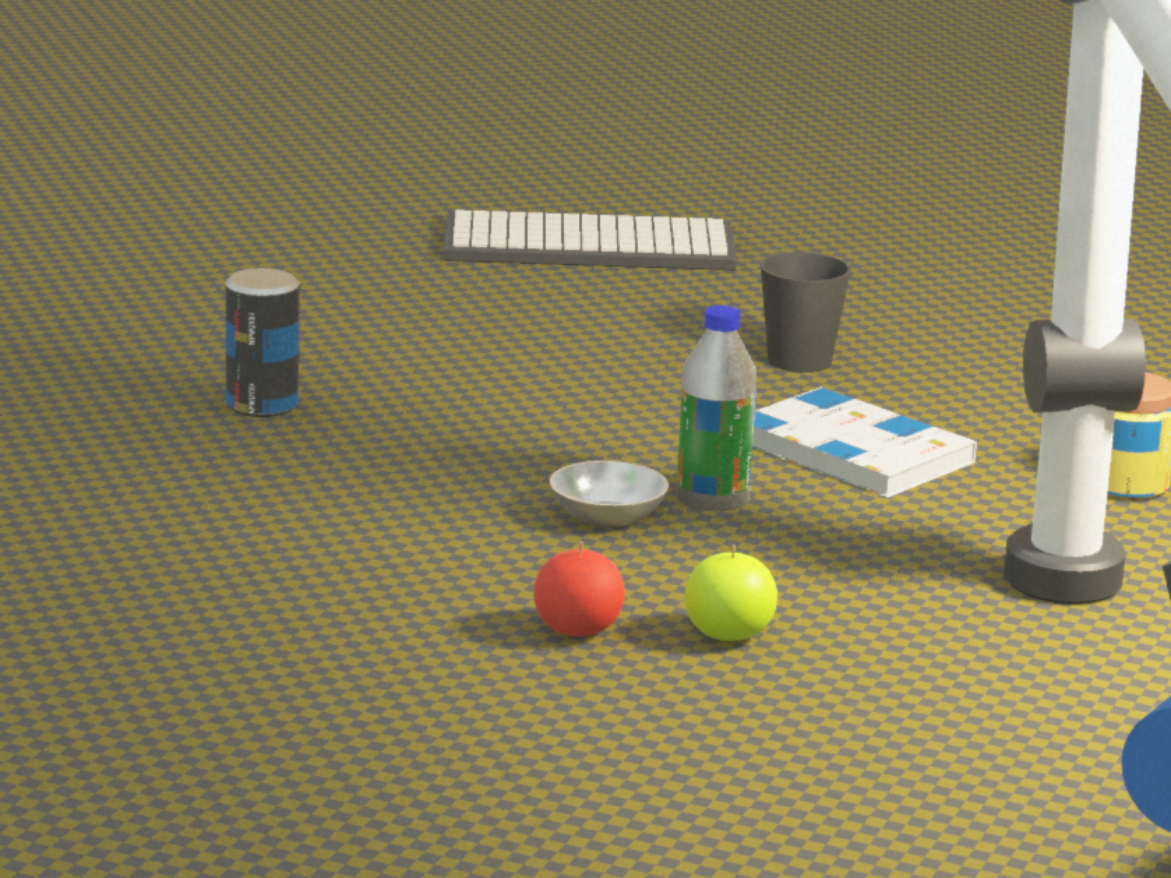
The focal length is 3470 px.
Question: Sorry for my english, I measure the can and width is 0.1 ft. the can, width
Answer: 0.1 ft.

